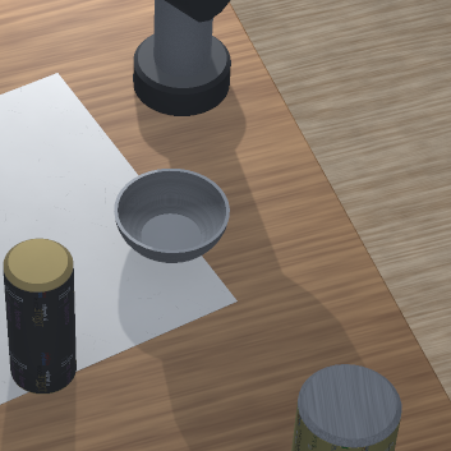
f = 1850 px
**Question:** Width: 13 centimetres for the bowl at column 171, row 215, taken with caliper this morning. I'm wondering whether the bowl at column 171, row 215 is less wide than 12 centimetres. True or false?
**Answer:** false

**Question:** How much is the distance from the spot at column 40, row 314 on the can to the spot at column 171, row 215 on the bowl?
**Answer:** 33 centimetres

